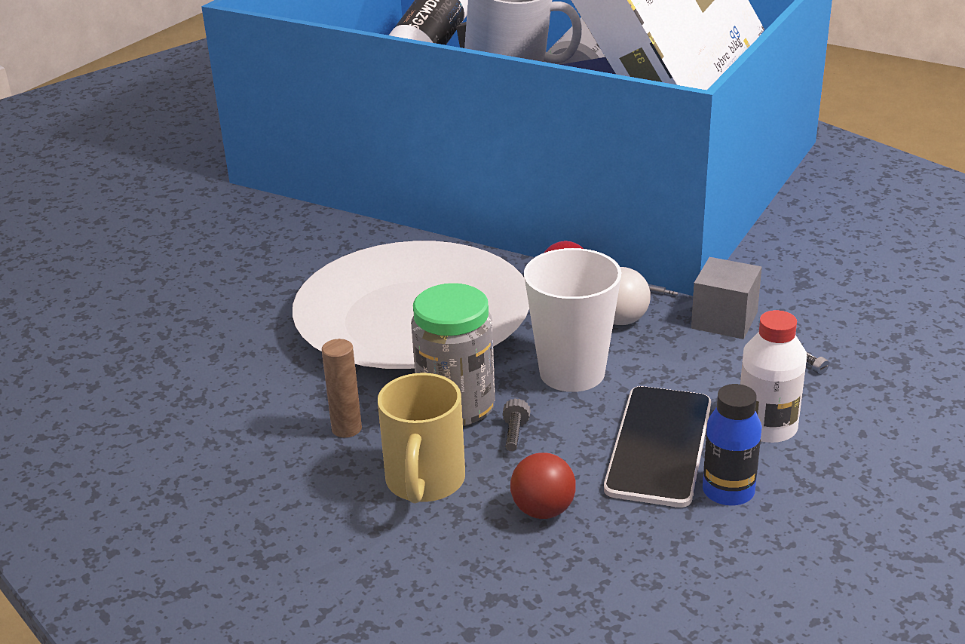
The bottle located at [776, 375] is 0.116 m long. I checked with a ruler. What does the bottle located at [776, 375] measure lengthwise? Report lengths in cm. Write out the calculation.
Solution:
True size ≈ 11.6 cm, as given
There's nothing to calculate: the length is 11.6 cm.
